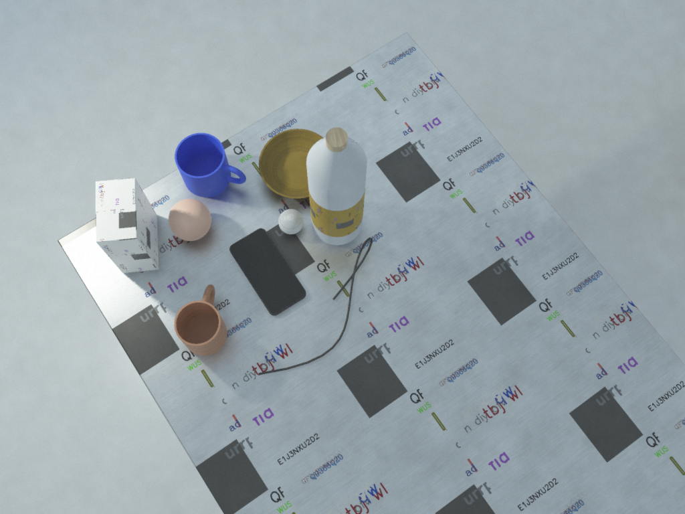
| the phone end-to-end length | 14.2 cm. |
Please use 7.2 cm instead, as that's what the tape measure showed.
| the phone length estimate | 7.2 cm. |
